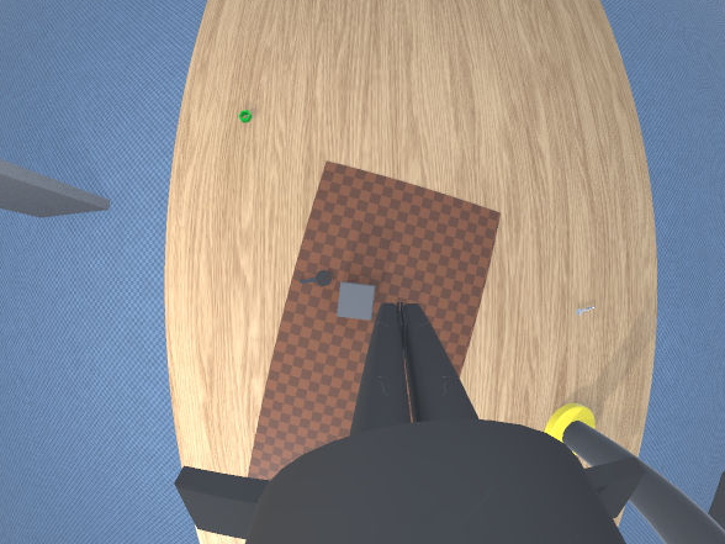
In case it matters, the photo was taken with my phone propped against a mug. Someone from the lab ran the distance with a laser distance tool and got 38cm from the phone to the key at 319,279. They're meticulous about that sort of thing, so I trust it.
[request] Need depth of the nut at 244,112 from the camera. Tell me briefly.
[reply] The depth at the nut at 244,112 is 38.1cm.
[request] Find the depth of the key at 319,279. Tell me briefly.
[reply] The depth at the key at 319,279 is 38cm.
